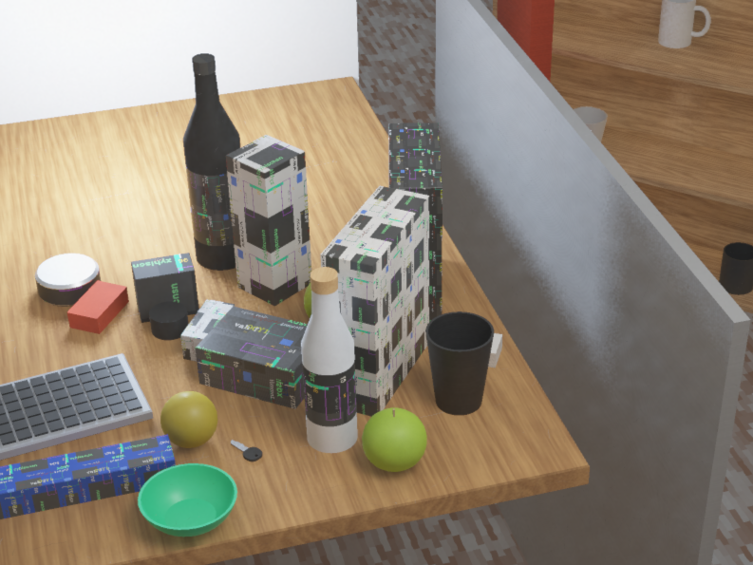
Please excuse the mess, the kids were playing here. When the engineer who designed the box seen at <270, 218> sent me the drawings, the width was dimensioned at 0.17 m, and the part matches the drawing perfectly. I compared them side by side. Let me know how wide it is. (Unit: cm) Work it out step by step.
True size ≈ 17.0 cm, as given
No estimate is needed, so the answer is 17.0 cm.
